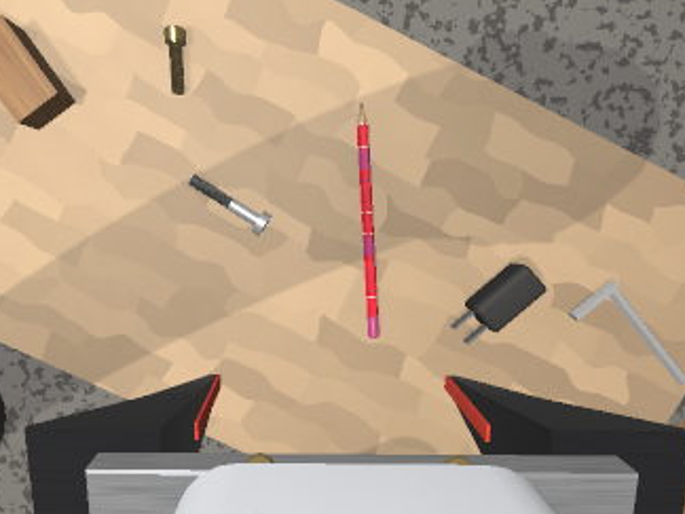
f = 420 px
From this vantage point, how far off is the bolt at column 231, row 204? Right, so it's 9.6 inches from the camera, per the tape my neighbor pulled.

9.6 inches

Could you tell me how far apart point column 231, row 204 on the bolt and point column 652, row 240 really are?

approx. 10.4 inches

